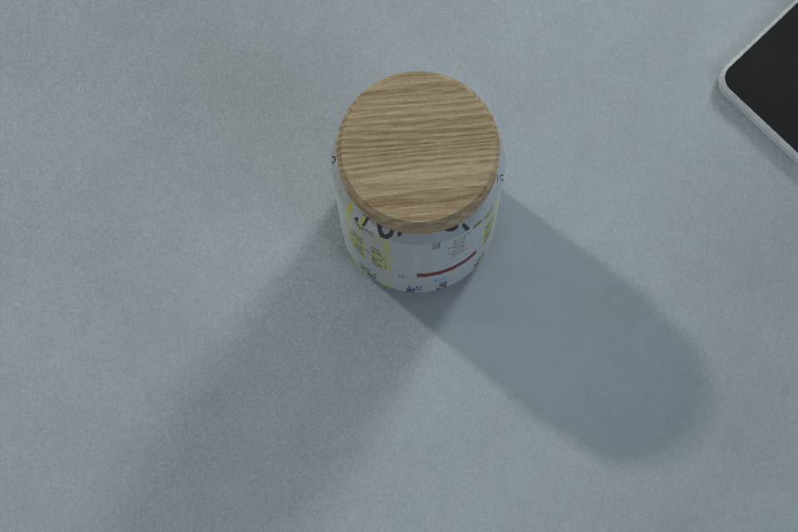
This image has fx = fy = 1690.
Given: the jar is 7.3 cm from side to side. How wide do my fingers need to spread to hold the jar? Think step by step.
Actual size = 7.3 cm (your figure)
There's nothing to calculate: the width is 7.3 cm.
